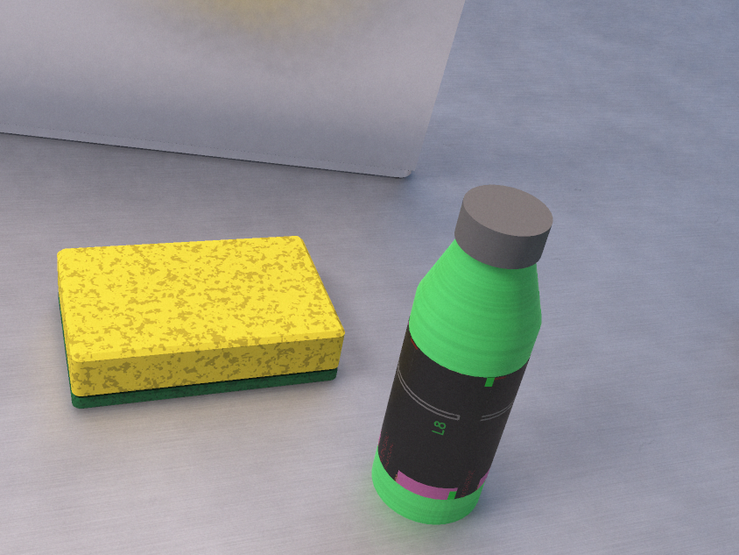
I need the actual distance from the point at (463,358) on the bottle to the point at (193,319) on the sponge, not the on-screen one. 5.2 inches
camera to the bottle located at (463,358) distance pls 12.6 inches
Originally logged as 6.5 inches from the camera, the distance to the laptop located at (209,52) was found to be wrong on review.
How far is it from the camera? 19.7 inches
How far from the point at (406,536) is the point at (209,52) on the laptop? 10.8 inches
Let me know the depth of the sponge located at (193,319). 15.7 inches
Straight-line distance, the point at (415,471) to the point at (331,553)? 1.7 inches
